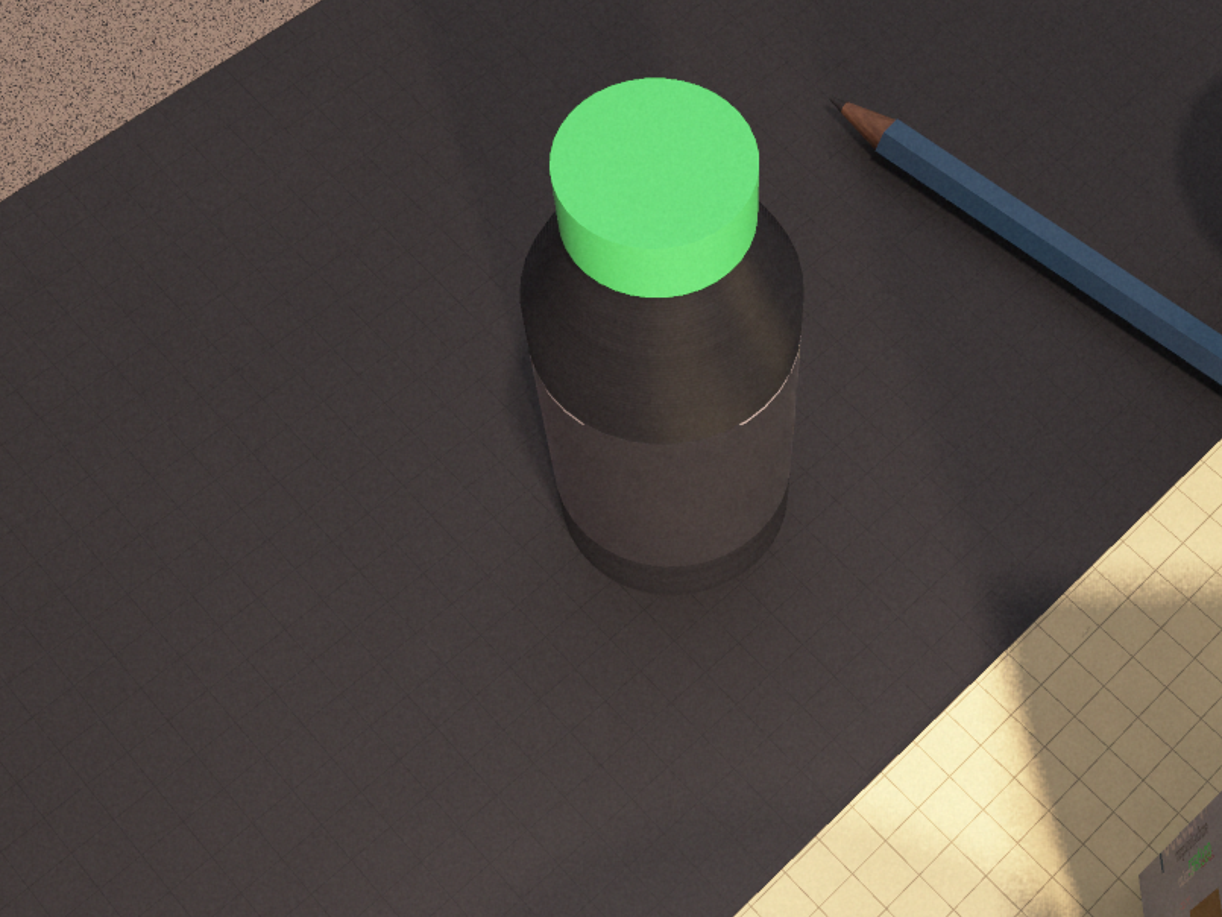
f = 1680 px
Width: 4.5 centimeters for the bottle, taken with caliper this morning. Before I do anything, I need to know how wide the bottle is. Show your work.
Actual size ≈ 4.5 cm (from the question)
There's nothing to calculate: the width is 4.5 cm.
